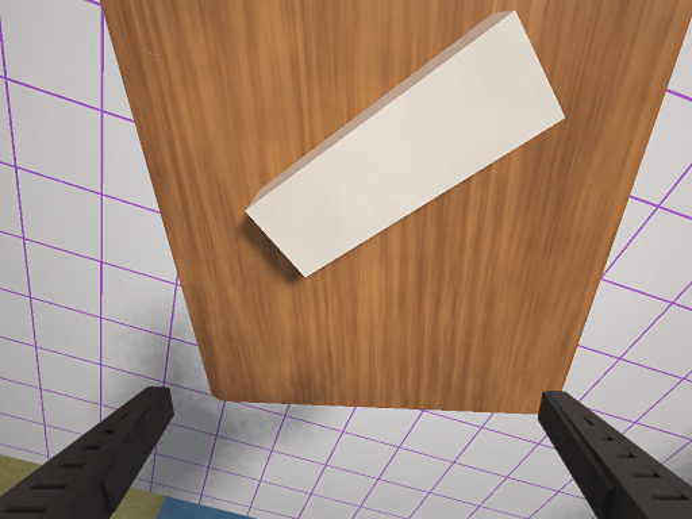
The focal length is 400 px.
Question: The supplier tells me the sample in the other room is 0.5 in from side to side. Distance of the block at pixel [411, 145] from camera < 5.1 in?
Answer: nope

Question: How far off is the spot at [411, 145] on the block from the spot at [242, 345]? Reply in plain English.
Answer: That's roughly 8.3 in.

